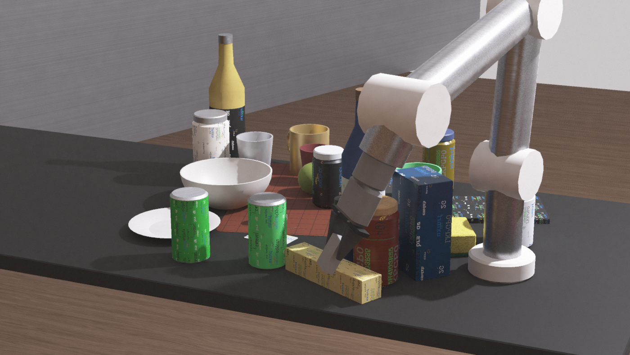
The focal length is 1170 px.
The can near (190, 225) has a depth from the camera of 7 ft.
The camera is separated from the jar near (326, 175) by 7 ft.
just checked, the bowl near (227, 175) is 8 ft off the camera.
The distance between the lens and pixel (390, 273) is 6 ft.
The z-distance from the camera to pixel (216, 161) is 8 ft.
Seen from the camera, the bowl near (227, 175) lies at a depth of 8 ft.
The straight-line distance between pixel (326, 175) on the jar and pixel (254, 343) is 4 ft.
